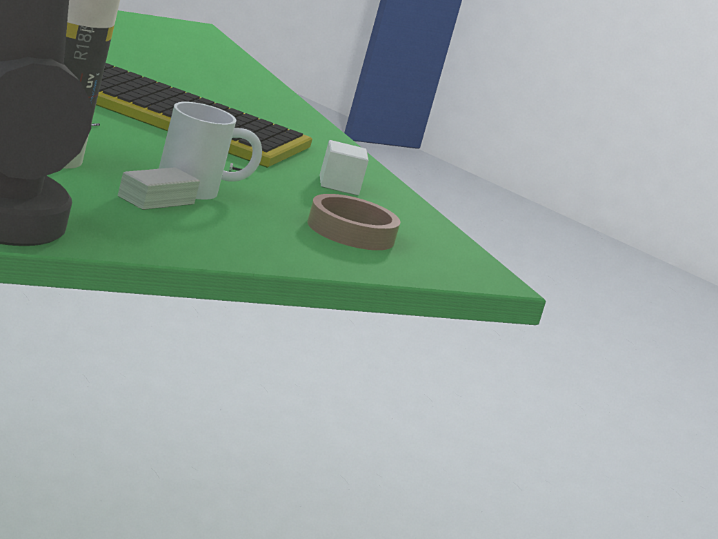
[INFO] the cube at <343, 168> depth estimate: 2.4 m
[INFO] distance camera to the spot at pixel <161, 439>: 3.5 m
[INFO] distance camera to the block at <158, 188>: 2.2 m
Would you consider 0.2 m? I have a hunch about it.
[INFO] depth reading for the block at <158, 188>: 2.2 m
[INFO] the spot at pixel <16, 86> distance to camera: 1.9 m
